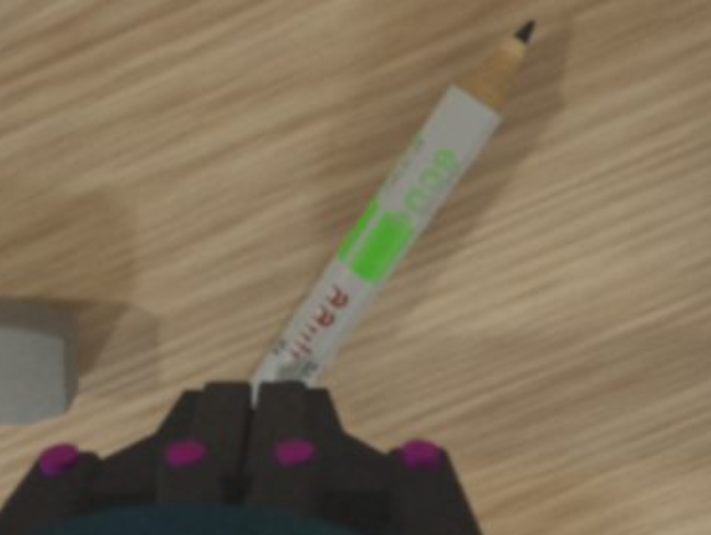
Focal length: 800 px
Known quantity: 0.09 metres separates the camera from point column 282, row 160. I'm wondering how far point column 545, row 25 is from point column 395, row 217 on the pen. about 0.03 metres
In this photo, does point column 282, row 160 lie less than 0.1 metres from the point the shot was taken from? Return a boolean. true
